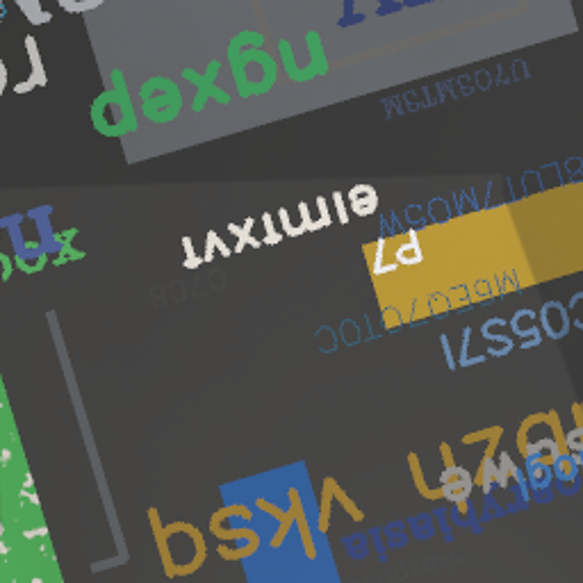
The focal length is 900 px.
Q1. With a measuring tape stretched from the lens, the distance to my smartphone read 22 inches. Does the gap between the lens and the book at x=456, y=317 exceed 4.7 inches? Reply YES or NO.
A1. YES.

